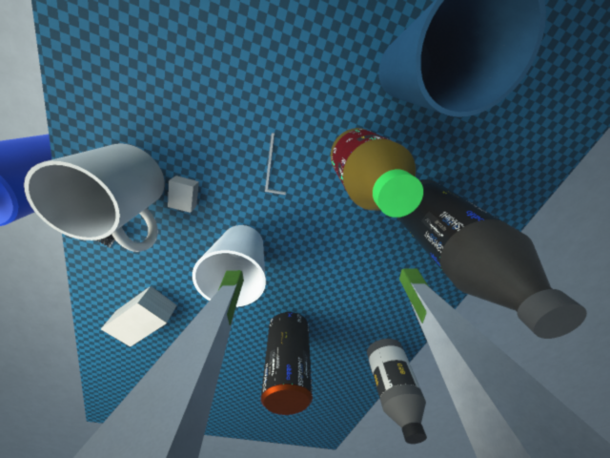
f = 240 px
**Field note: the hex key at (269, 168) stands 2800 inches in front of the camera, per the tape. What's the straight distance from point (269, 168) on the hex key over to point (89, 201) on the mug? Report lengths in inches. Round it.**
roughly 8 inches

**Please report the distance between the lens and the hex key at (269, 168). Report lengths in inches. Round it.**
About 11 inches, going by the photo. Is 2800 inches a typo?

